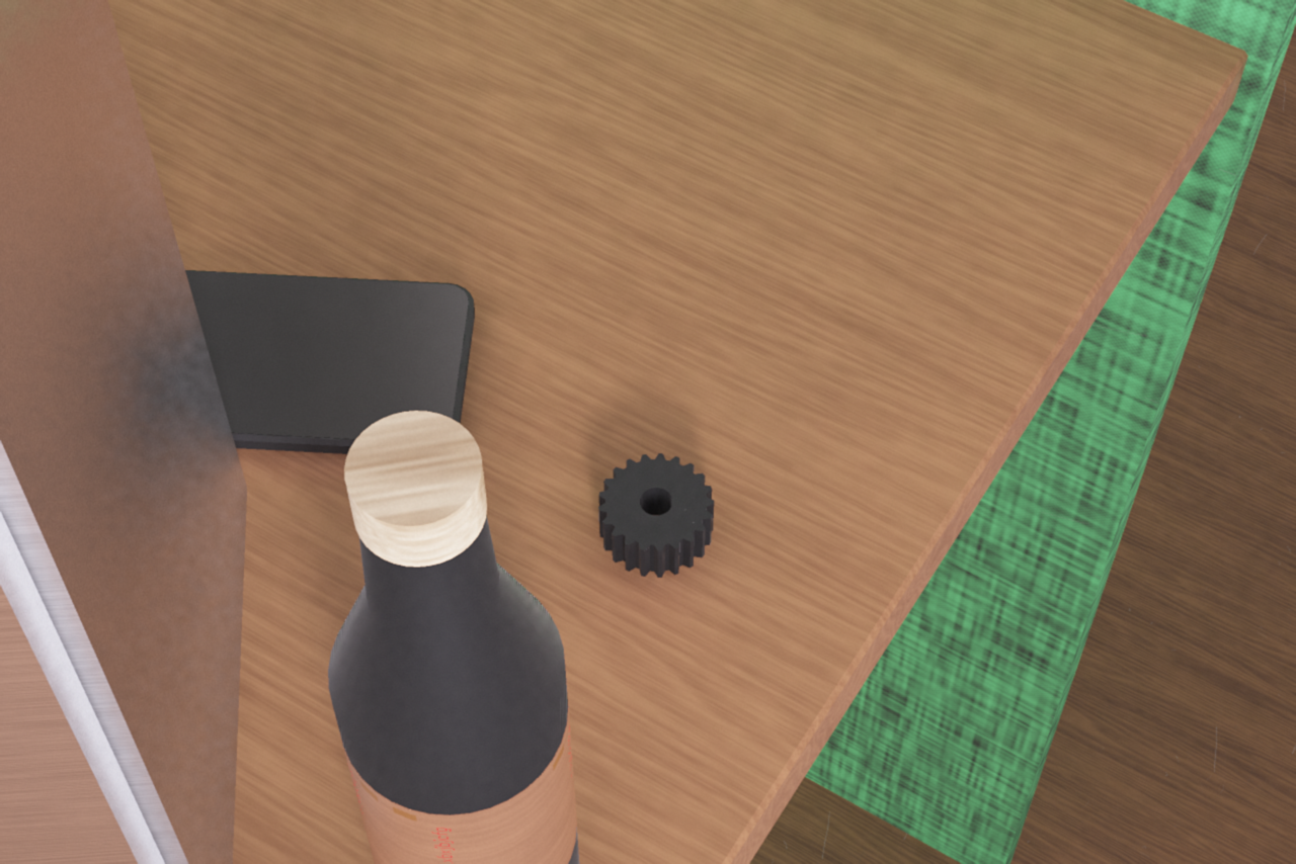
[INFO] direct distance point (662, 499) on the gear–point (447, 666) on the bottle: 22.5 centimetres
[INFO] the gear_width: 3.7 centimetres
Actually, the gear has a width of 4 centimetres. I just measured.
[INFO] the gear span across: 4 centimetres
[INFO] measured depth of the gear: 78.7 centimetres
